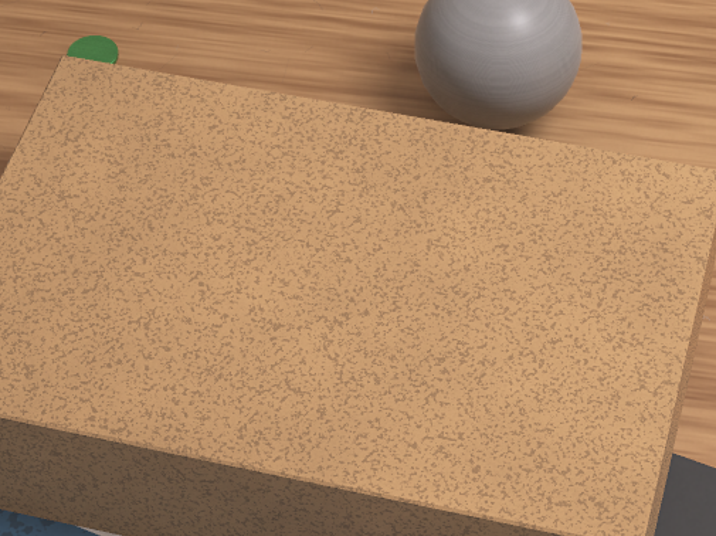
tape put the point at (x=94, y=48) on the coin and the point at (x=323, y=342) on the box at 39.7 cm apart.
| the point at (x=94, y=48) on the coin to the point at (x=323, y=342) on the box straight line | 39.7 cm. |
